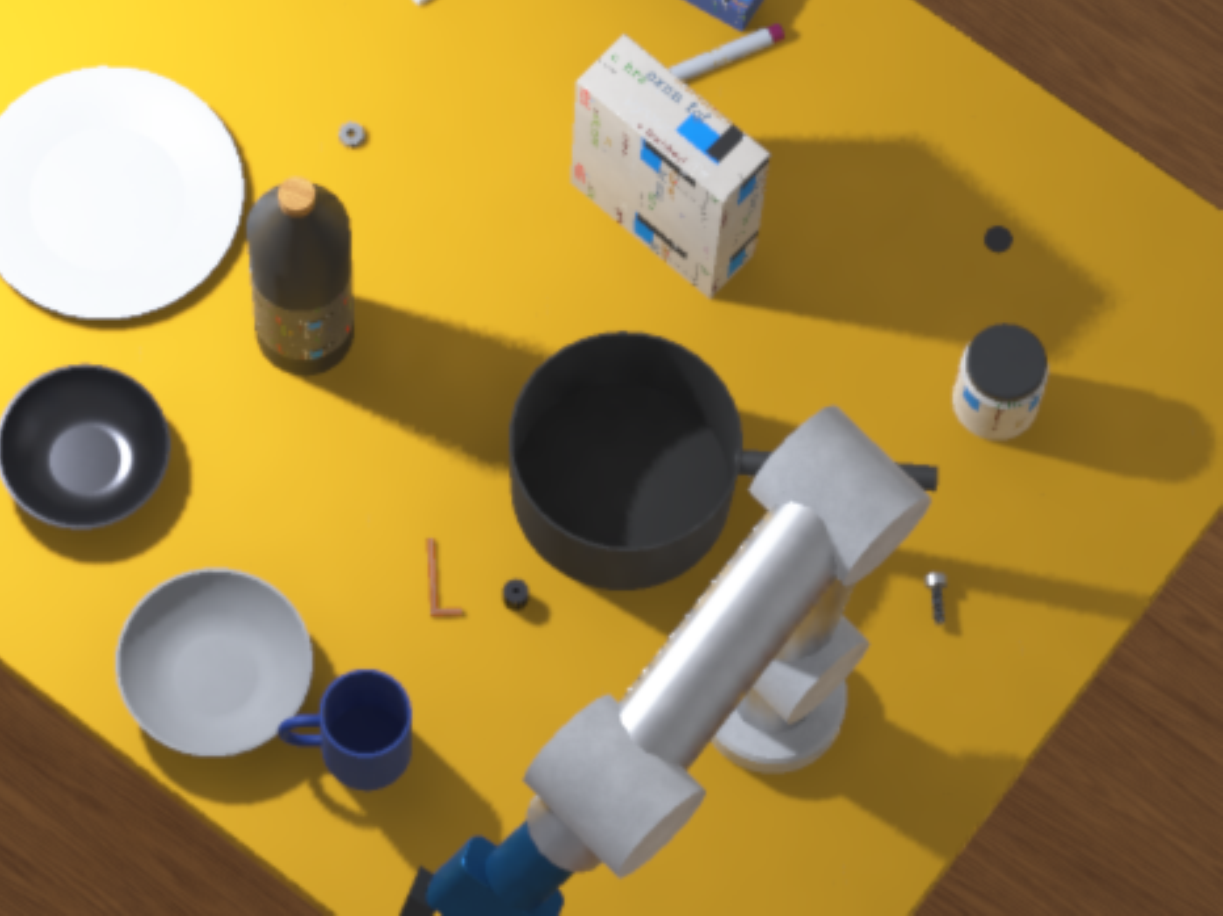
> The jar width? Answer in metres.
Approx. 0.07 meters.
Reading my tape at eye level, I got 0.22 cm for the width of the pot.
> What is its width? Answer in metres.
That 0.22 cm doesn't fit this picture. I'd estimate 0.22 meters.
